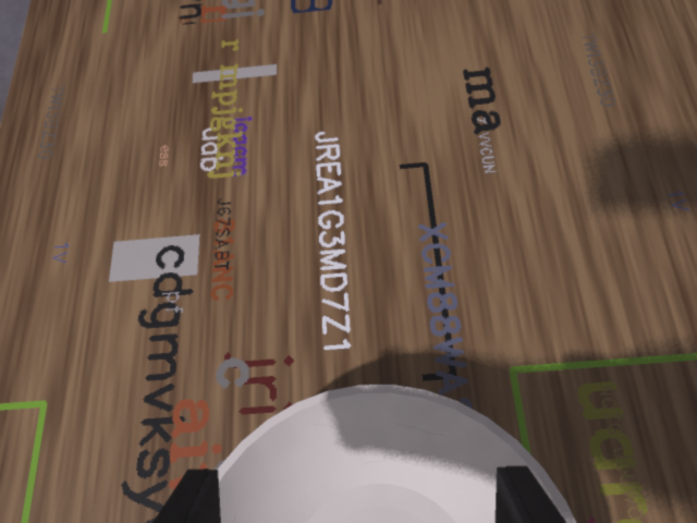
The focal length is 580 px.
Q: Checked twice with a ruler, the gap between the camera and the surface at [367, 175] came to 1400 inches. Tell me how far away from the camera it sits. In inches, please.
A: 1400 inches can't be right. It looks like about 11.4 inches.
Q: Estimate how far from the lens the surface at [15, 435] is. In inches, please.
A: 9.8 inches.
